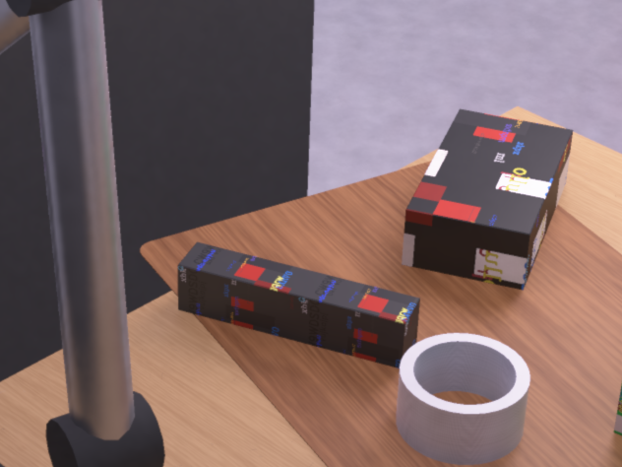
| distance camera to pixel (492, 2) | 382 centimeters |
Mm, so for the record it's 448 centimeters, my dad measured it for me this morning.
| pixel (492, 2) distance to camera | 448 centimeters |
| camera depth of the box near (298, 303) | 158 centimeters |
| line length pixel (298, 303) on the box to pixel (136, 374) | 16 centimeters |
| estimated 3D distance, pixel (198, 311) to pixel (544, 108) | 249 centimeters |
